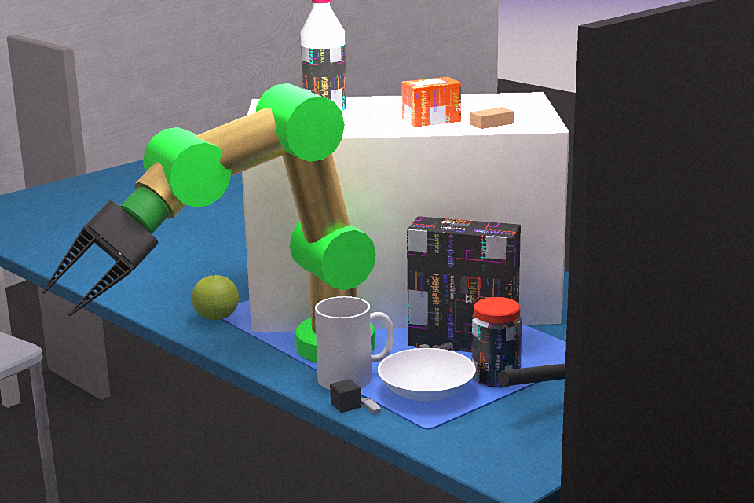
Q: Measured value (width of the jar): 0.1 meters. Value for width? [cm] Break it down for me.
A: Physical size ~ 10.0 cm (given)
There's nothing to calculate: the width is 10.0 cm.
